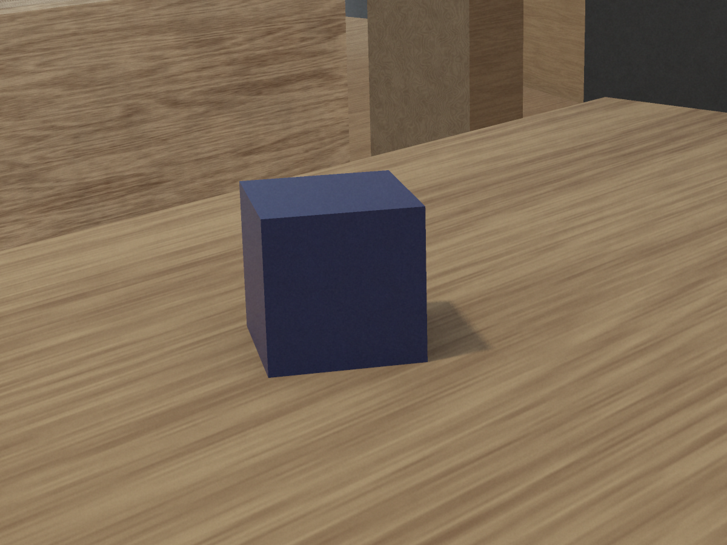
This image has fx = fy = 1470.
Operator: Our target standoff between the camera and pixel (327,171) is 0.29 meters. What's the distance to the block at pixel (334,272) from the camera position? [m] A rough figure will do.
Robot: 0.34
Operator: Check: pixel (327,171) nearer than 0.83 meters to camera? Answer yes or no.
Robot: yes
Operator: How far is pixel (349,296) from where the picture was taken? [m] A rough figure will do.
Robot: 0.34
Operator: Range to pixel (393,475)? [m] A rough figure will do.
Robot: 0.29
